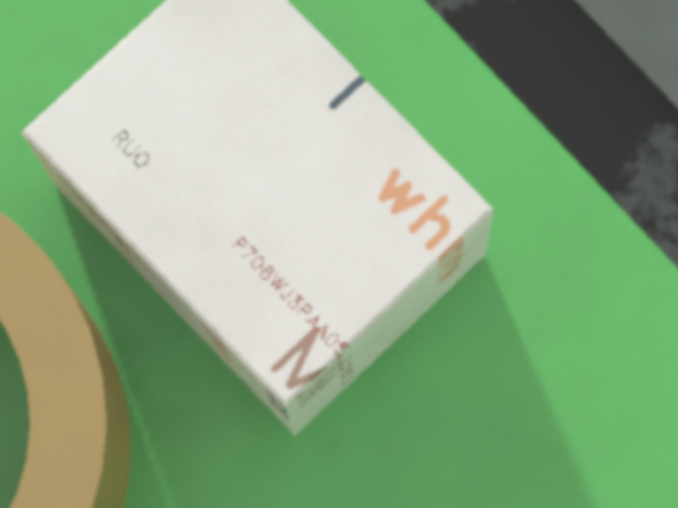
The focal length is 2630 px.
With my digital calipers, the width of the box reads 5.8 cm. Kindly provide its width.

5.8 cm

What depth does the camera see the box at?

Approximately 51.6 cm

